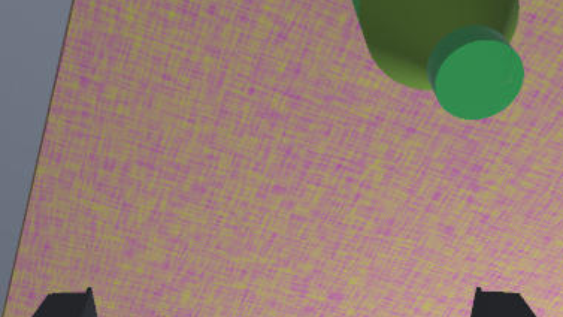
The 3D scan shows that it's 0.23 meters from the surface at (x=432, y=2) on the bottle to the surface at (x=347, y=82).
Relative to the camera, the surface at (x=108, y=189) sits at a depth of 0.572 meters.
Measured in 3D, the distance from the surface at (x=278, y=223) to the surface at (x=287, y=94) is 0.134 meters.
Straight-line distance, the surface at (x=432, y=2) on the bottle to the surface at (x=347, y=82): 0.23 meters.
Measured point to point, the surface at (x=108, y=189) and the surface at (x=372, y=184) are 0.236 meters apart.
